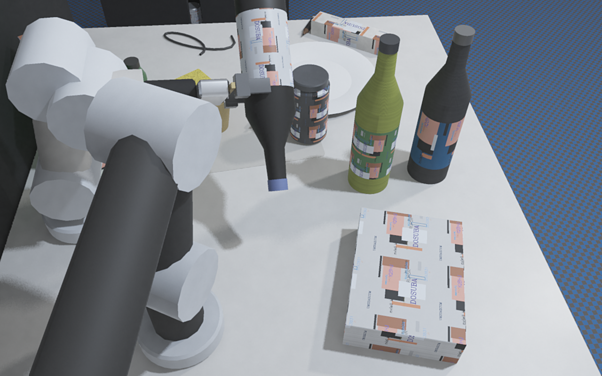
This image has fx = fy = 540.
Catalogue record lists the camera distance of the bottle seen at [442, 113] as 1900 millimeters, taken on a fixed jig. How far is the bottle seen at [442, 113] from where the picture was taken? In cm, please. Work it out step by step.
Distance from the camera = 190.0 cm (as stated)
Answer: 190.0 cm
